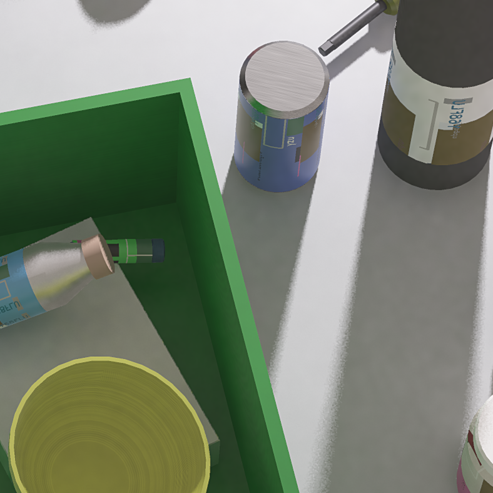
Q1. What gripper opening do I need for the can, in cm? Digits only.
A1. 7

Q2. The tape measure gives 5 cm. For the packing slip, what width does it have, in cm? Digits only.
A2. 5

